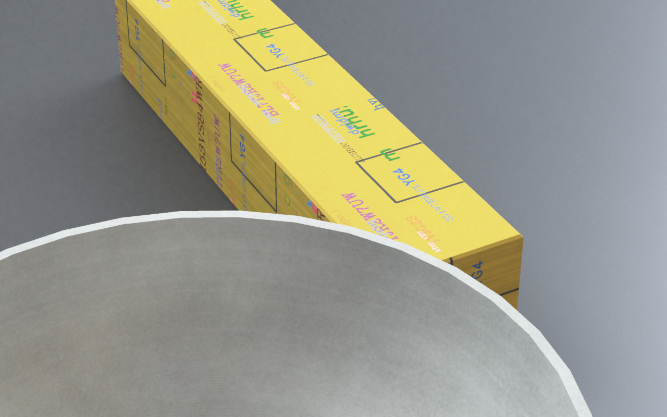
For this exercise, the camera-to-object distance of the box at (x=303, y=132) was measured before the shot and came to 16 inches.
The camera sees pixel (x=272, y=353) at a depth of 13.9 inches.
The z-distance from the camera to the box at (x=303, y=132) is 16 inches.
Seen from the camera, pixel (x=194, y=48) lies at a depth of 17.3 inches.
